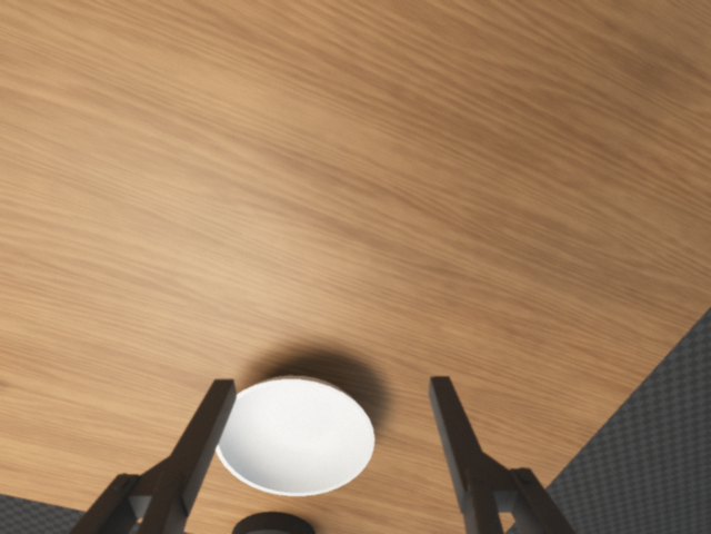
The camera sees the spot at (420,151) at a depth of 21 centimetres.
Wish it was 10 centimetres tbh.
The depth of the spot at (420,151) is 21 centimetres.
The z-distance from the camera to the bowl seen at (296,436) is 30 centimetres.
